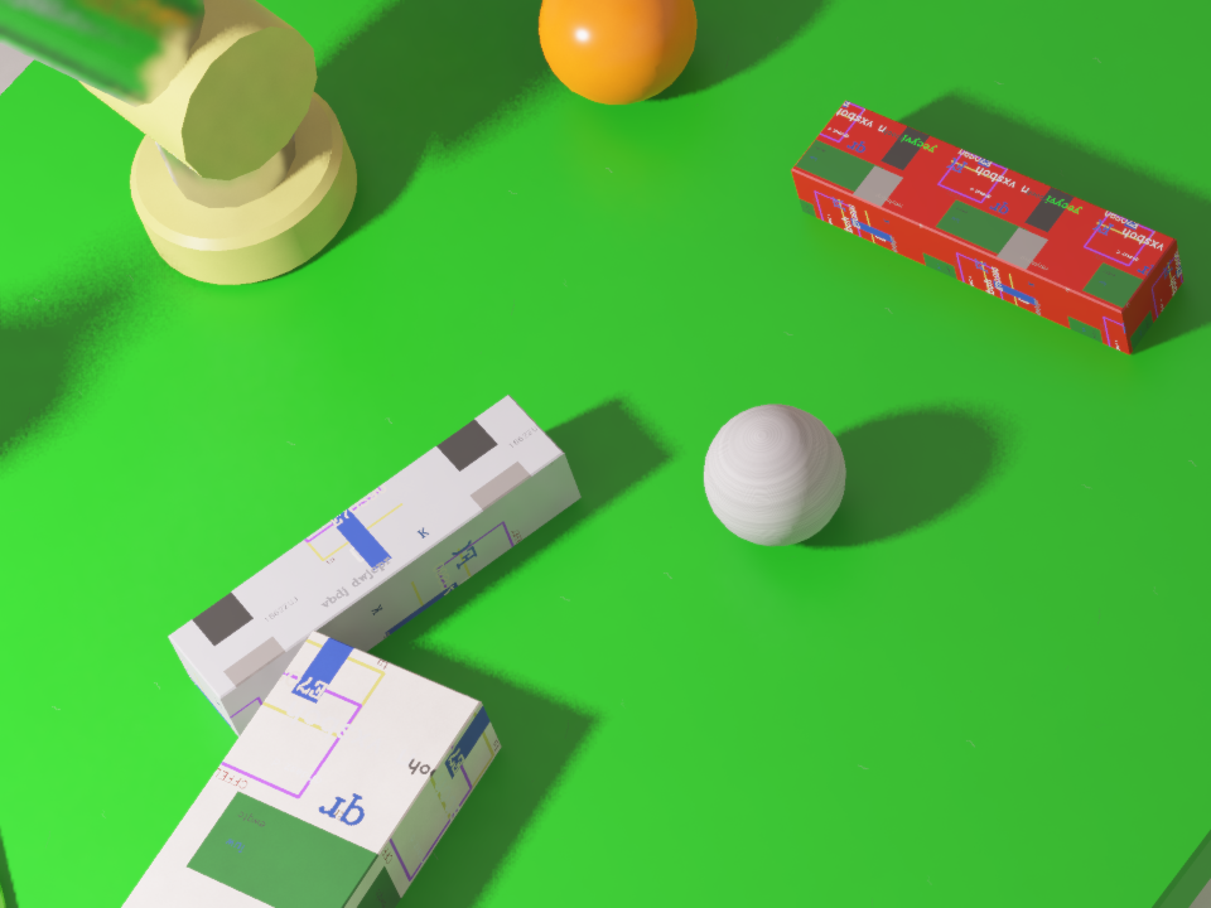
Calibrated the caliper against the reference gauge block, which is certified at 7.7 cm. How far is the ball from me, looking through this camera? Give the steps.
True size ≈ 6.2 cm
Edges: (704, 474), (845, 474)
Size in the image = 845 − 704 = 141 px
Focal length ≈ 4530 px
Distance = focal length × true size ÷ size in the image = 4530 × 6.2 ÷ 141 = 199.2 cm
